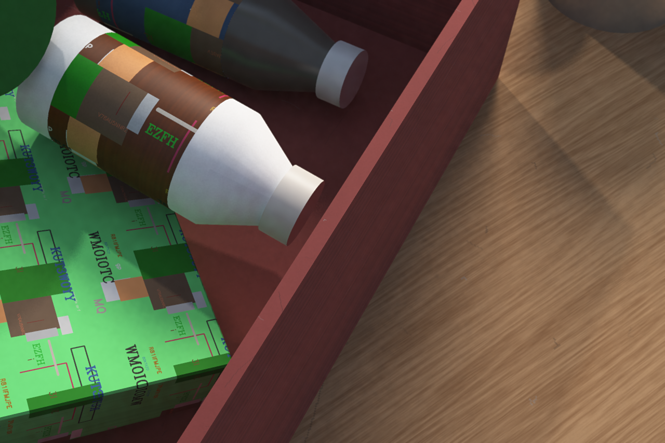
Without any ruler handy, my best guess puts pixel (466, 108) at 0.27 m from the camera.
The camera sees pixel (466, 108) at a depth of 0.387 m.
